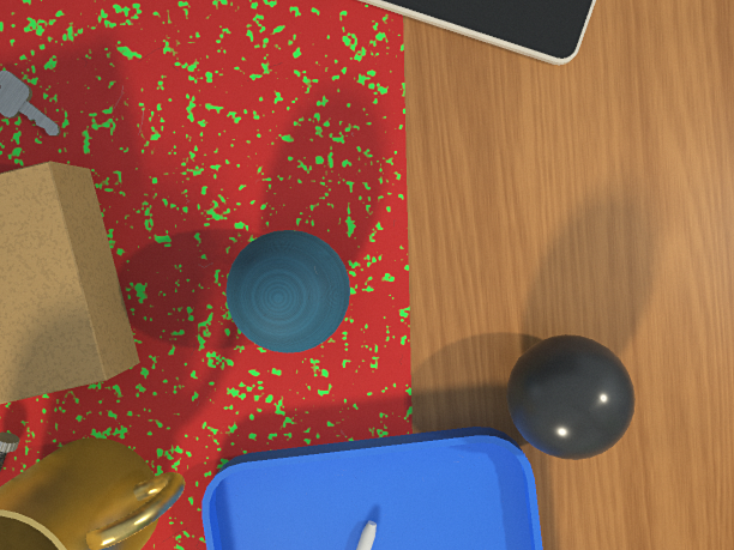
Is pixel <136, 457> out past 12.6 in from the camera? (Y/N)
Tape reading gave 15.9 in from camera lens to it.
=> Y
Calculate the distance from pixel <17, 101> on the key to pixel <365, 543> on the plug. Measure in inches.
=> 13 in
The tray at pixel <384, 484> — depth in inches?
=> 15.7 in
